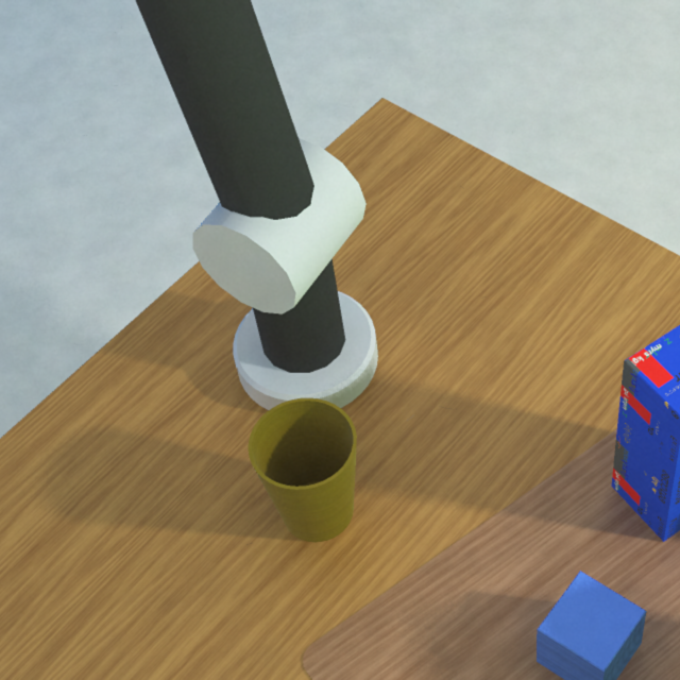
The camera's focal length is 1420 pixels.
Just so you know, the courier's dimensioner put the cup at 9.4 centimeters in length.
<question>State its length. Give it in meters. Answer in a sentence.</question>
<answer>You said it's 0.094 metres.</answer>
